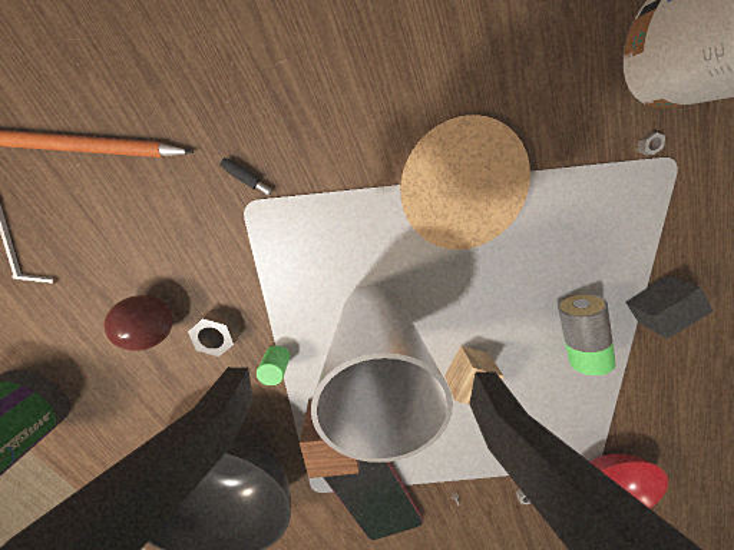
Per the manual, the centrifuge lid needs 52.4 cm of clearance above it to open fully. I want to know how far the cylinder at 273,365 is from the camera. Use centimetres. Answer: The camera is 24.2 cm from the cylinder at 273,365.
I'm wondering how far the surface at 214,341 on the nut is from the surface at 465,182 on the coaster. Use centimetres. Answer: roughly 24.2 cm
